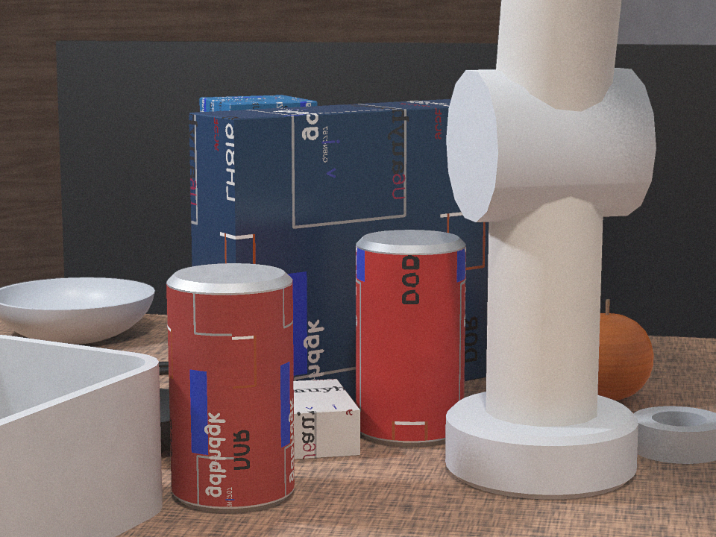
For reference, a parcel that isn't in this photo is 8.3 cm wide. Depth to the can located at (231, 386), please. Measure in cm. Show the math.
True size ≈ 6.5 cm
Edges: (169, 388), (293, 387)
Apparent size = √((293 - 169)² + (388 - 387)²) = 124 px
Focal length ≈ 1510 px
Distance = focal length · true size / apparent size = 1510 · 6.5 / 124 = 79.2 cm
